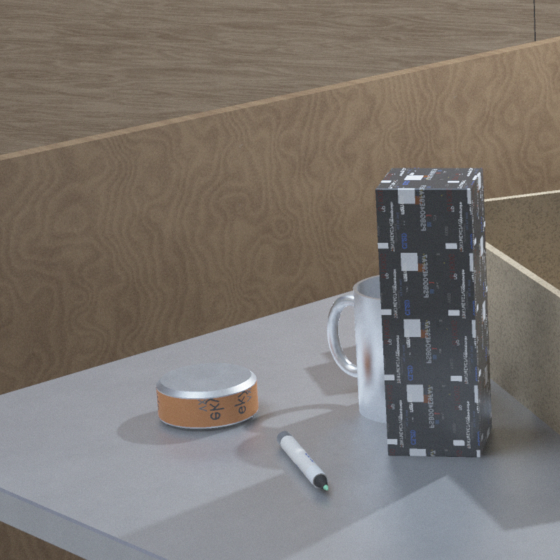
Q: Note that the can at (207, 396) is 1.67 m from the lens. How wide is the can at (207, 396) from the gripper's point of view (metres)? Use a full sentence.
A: The width across the can at (207, 396) works out to 0.07 m.
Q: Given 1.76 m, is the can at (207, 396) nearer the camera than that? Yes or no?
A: yes
